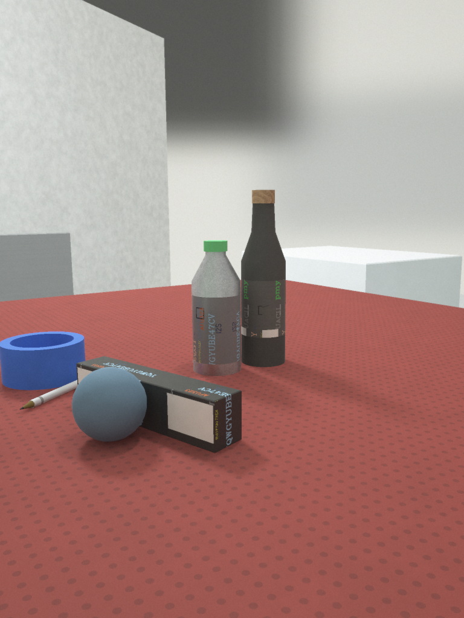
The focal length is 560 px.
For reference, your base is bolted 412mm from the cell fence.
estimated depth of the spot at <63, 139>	4442mm
